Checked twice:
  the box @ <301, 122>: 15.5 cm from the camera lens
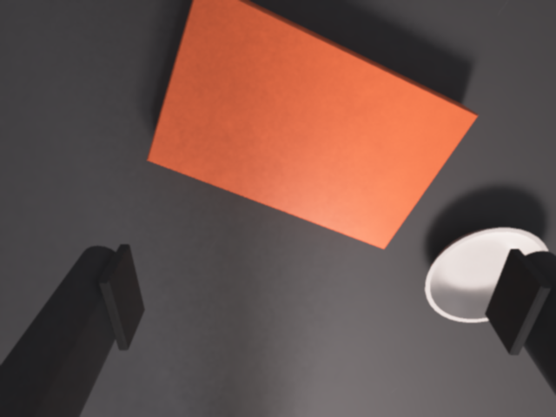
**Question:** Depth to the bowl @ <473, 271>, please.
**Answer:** 21 cm

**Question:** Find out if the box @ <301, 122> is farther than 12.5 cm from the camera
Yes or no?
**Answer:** Yes

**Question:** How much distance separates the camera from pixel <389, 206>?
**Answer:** 17.5 cm

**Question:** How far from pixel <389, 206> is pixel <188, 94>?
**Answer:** 9.9 cm

